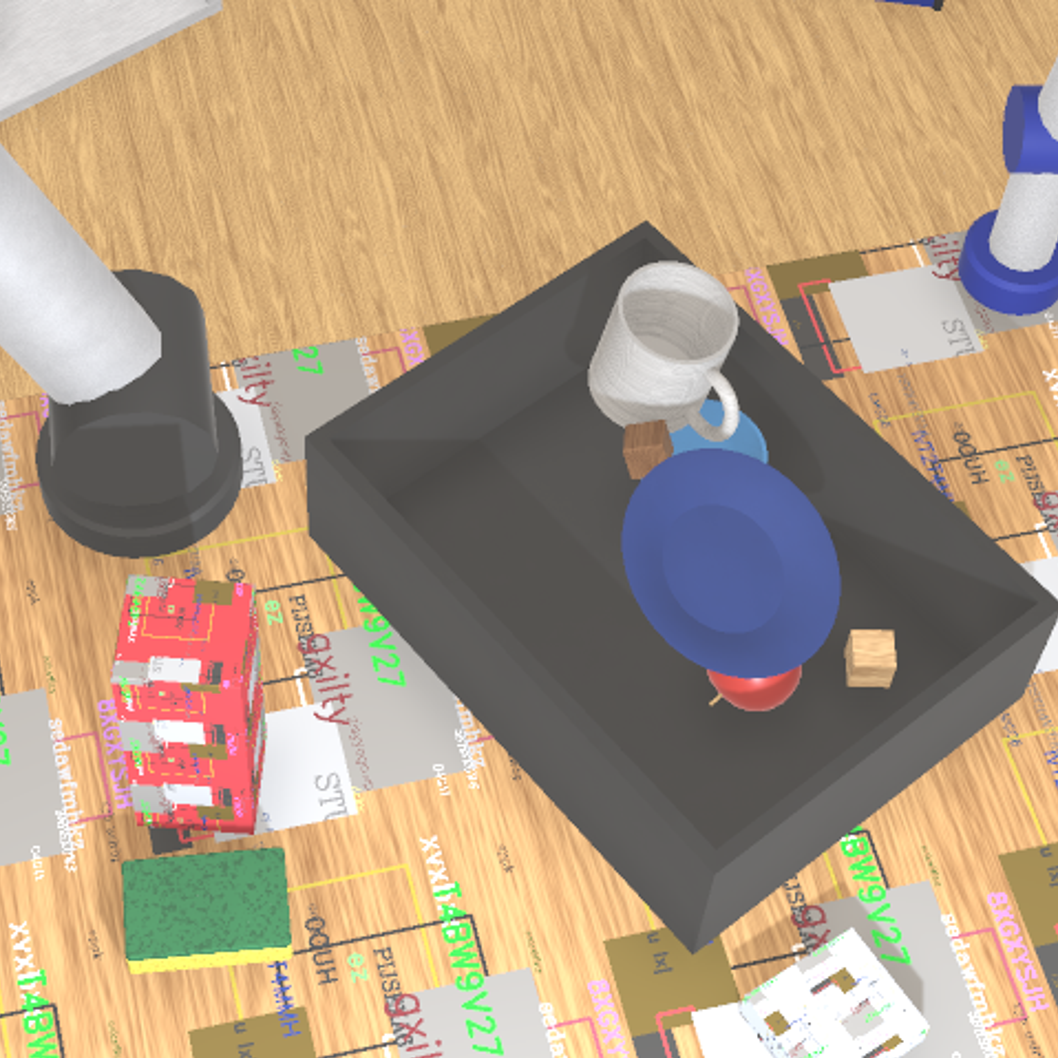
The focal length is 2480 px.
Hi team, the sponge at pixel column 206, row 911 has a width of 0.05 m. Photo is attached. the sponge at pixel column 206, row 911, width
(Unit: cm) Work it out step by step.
Physical size ~ 5.0 cm, as given
No estimate is needed, so the answer is 5.0 cm.
